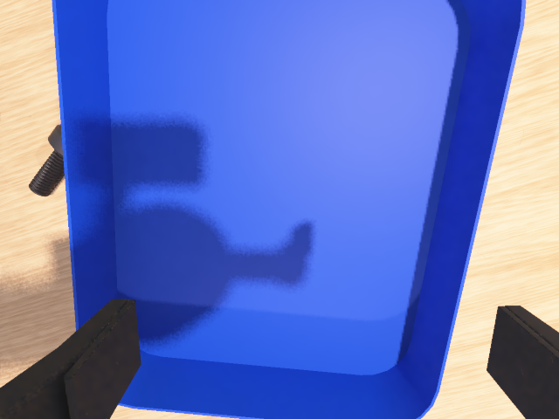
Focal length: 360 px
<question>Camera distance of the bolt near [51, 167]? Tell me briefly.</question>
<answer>Estimated at 26.3 cm.</answer>
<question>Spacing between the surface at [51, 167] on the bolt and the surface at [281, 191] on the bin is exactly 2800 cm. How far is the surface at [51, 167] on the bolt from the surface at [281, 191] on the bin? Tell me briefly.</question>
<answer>About 17.1 cm, going by the photo. Is 2800 cm a typo?</answer>
